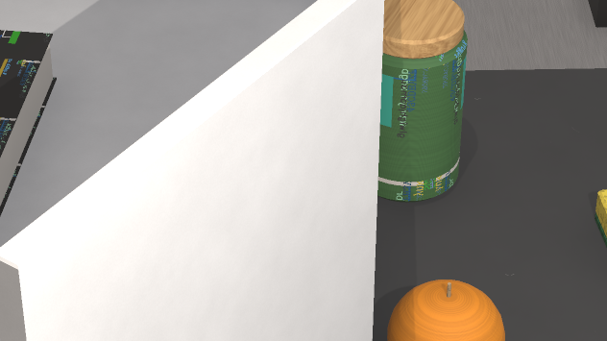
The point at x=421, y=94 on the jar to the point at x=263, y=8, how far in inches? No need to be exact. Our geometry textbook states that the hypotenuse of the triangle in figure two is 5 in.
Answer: About 6 in, straight-line.
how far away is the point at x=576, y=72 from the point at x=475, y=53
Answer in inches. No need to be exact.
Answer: About 57 in, straight-line.
